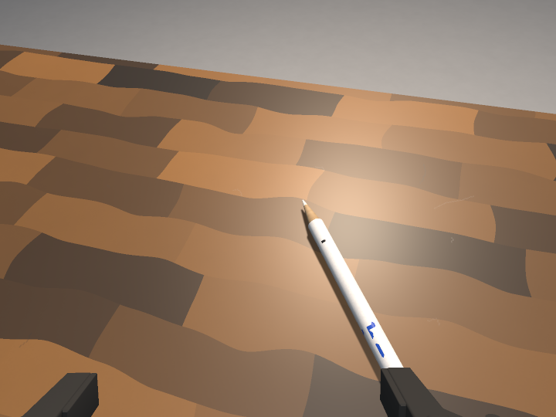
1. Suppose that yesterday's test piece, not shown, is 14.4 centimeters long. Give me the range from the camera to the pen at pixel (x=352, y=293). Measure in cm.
The distance between the lens and the pen at pixel (x=352, y=293) is 21.6 centimeters.
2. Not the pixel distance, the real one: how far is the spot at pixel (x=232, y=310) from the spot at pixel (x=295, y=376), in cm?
The direct distance between the spot at pixel (x=232, y=310) and the spot at pixel (x=295, y=376) works out to 4.7 centimeters.
